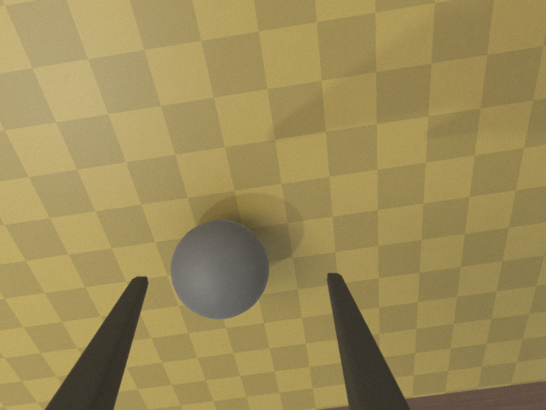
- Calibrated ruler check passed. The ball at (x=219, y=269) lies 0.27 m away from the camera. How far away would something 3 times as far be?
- 0.81 m.
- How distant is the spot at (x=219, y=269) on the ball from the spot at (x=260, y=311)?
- 0.126 m.
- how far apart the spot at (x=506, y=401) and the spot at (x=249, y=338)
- 1.888 m.
